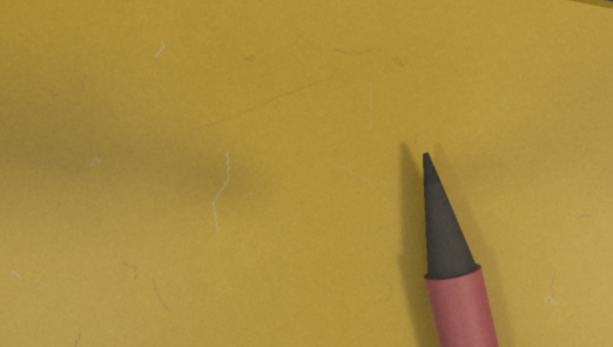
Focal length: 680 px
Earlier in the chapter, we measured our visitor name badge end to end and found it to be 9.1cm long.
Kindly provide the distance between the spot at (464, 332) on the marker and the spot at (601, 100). 5.9cm
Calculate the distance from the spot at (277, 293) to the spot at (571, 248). 6.7cm
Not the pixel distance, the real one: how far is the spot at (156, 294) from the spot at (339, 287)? 4.4cm
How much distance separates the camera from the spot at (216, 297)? 16.1cm
